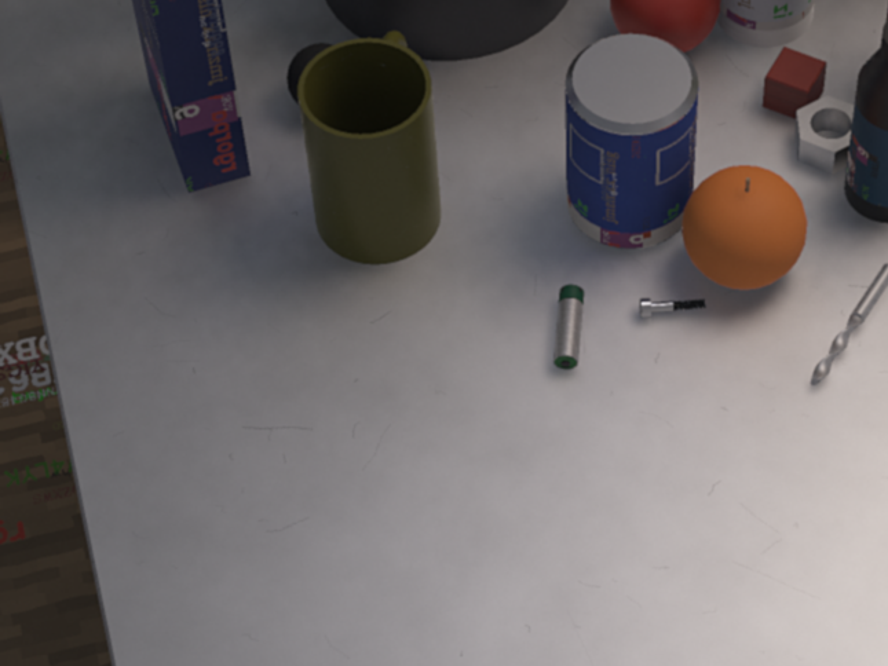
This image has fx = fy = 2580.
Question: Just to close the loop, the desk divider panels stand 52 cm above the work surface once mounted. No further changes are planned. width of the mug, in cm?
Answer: 7

